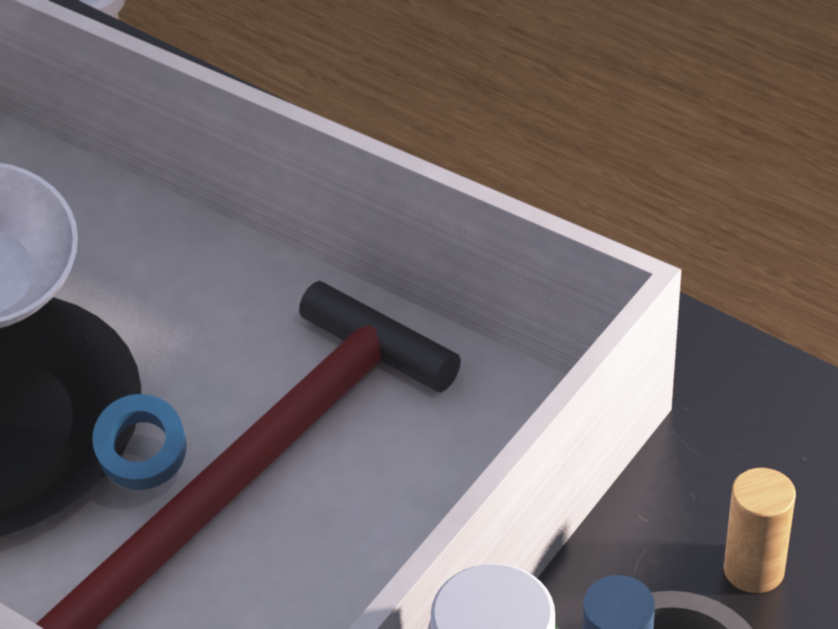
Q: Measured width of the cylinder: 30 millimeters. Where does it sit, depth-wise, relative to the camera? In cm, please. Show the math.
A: Real span = 3.0 cm (as stated)
Opposite edges: (727, 527), (789, 533)
Apparent span = sqrt((789 - 727)^2 + (533 - 527)^2) = 62 px
Focal length ≈ 1990 px
Distance = focal length * real span / apparent span = 1990 * 3.0 / 62 = 96.3 cm
